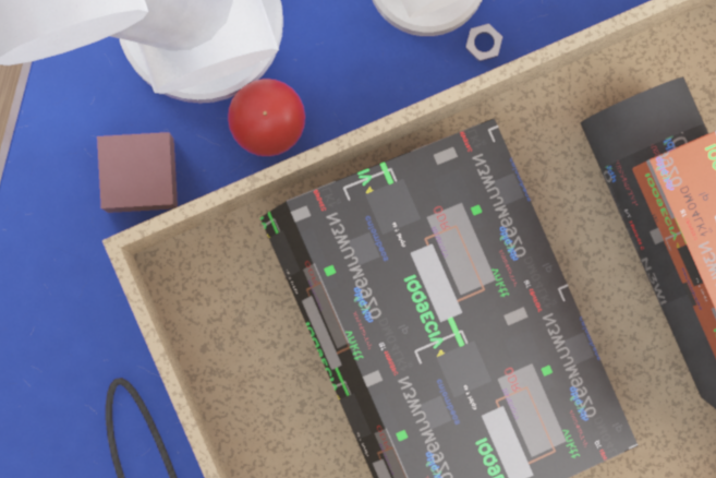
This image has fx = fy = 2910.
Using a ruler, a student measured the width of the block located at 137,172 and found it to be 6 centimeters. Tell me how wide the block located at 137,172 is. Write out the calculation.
Real span ≈ 6.0 cm (given)
Answer: 6.0 cm
